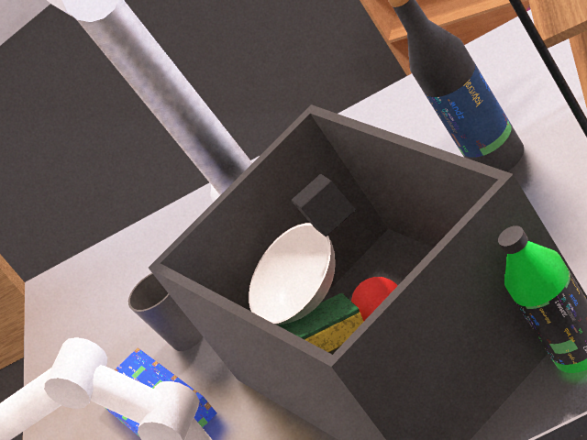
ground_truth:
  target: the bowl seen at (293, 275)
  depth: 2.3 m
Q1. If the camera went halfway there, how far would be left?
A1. 1.15 m

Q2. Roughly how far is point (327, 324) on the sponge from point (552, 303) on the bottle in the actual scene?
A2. Roughly 0.32 m

